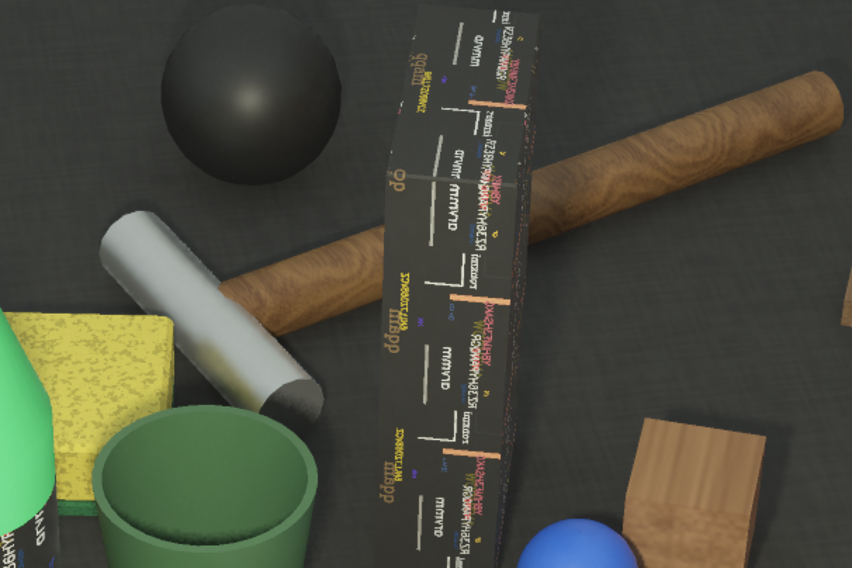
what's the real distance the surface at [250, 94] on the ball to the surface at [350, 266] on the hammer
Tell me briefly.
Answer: Close to 0.08 m.
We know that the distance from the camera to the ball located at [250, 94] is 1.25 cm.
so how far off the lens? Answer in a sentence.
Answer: I think there's been a mix-up: it looks like 1.25 m, not 1.25 cm.
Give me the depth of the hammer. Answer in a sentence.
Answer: The hammer sits about 1.22 m away.
